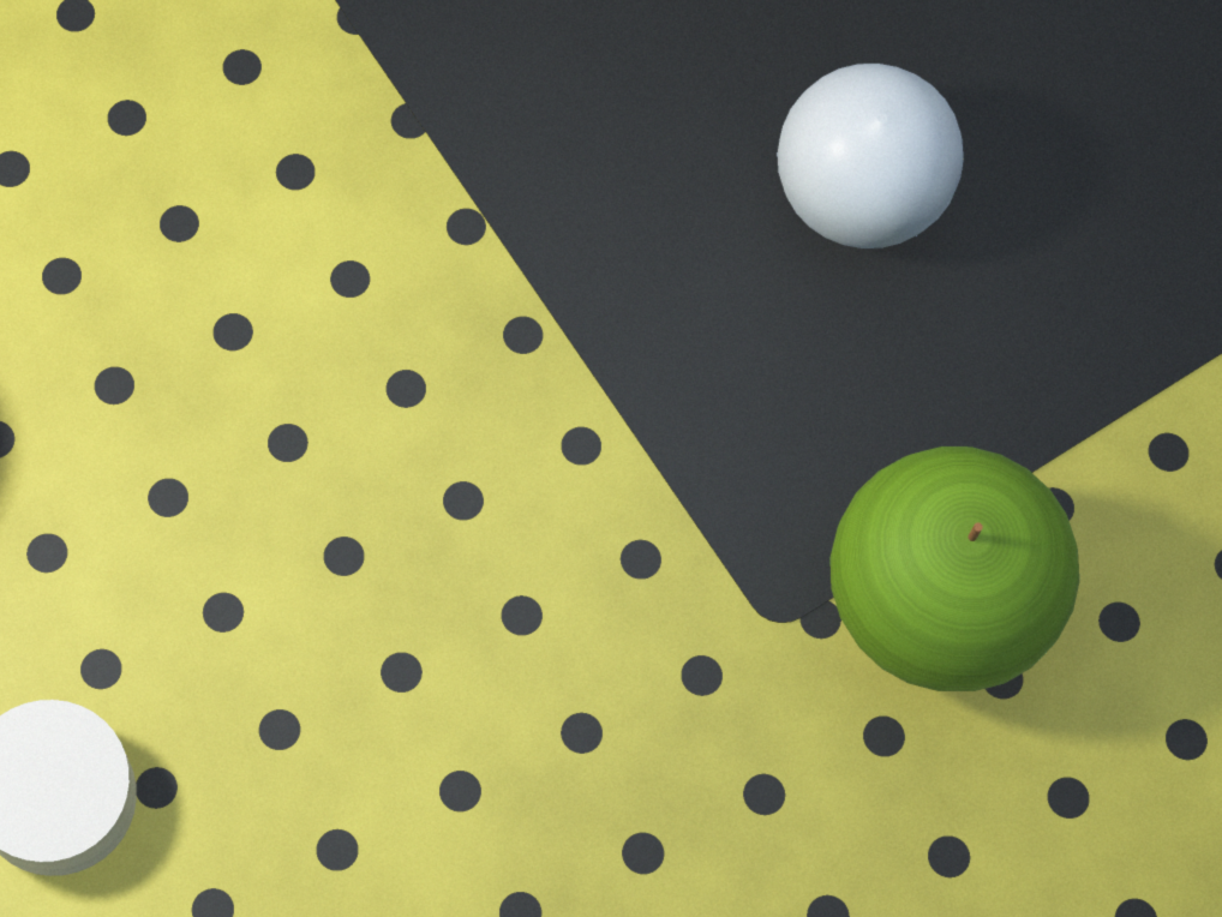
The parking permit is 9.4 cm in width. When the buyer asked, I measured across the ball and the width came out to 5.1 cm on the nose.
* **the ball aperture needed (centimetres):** 5.1
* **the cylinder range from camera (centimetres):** 82.1
